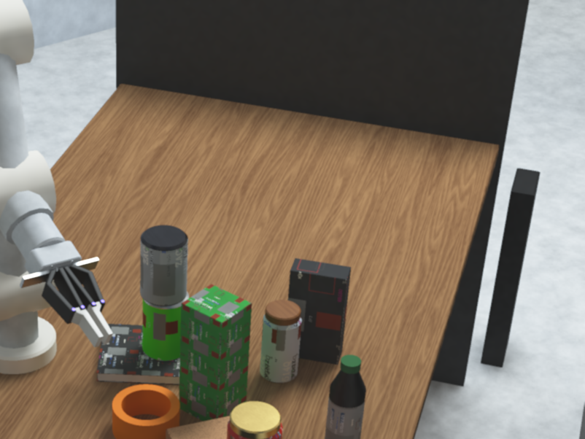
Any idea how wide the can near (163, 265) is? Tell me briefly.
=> Probably around 0.07 metres.
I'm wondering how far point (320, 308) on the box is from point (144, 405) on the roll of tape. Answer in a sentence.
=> They're about 0.33 metres apart.
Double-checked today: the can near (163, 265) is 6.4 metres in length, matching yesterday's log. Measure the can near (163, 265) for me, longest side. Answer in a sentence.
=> Roughly 0.13 metres. The 6.4 metres figure must have the wrong number or unit.
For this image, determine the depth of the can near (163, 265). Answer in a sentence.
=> The can near (163, 265) sits about 2.22 metres away.
